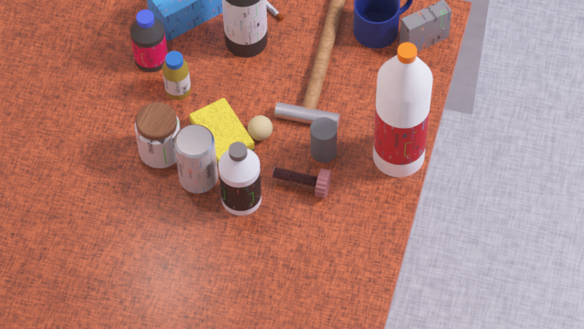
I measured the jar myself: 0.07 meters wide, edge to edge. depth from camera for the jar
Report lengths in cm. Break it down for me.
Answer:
Physical span = 7.0 cm, as given
Opposite edges: (136, 135), (175, 135)
Apparent span = 175 − 136 = 39 px
Focal length ≈ 1650 px
Depth = focal length × physical span / apparent span = 1650 × 7.0 / 39 = 296.2 cm
